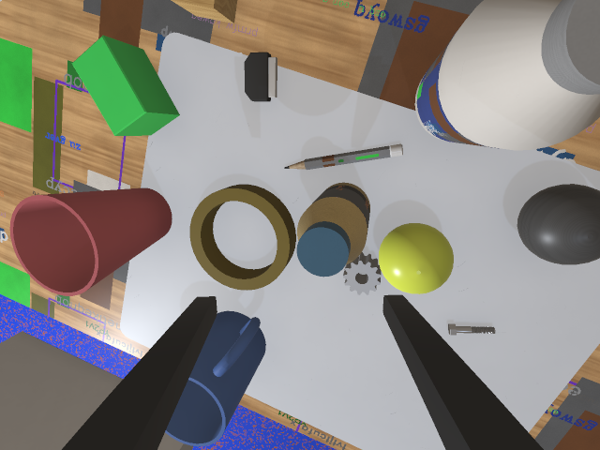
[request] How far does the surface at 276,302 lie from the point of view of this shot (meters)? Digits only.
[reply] 0.334
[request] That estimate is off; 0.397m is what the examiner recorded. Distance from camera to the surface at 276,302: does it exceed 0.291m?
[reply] Yes.
